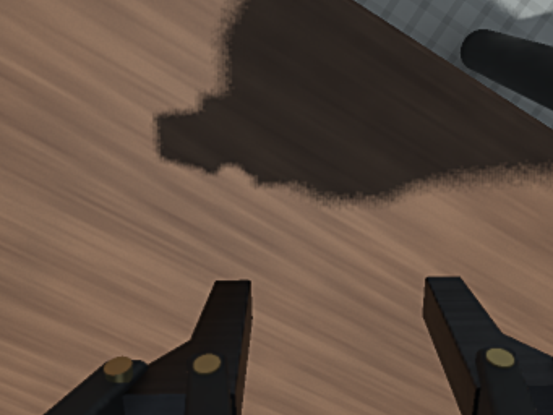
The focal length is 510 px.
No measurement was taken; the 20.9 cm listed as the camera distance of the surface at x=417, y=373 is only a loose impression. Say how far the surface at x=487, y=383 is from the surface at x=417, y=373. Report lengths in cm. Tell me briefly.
Somewhere around 14.4 cm.
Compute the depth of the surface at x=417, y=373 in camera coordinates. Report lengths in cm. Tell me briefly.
Estimated at 22.2 cm.
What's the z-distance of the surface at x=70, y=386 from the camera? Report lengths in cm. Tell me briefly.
22.8 cm or so.
